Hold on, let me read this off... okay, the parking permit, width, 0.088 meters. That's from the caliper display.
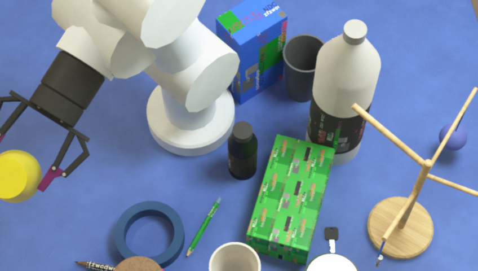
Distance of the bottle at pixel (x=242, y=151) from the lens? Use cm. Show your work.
True span ≈ 4.4 cm
Edge pixels: (228, 150), (257, 150)
Apparent span = 257 - 228 = 29 px
Focal length ≈ 840 px
Depth = focal length × true span / apparent span = 840 × 4.4 / 29 = 127.4 cm
